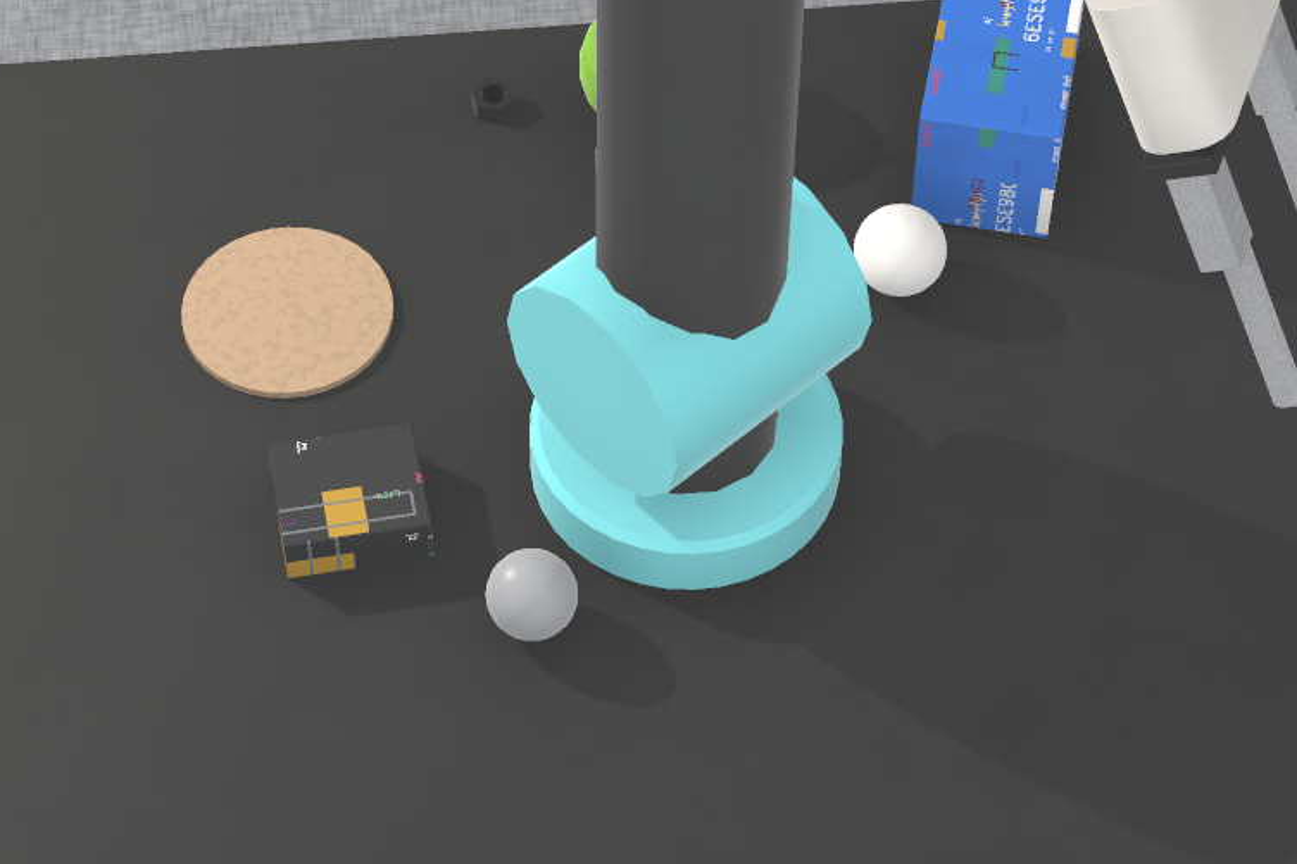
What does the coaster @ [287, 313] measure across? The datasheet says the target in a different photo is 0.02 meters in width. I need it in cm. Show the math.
Distance from the camera ≈ 176.3 cm
Endpoints: (181, 313), (392, 313)
Span in the image = 392 − 181 = 211 px
Focal length ≈ 3810 px
Actual span = distance from the camera × span in the image / focal length = 176.3 × 211 / 3810 = 9.8 cm
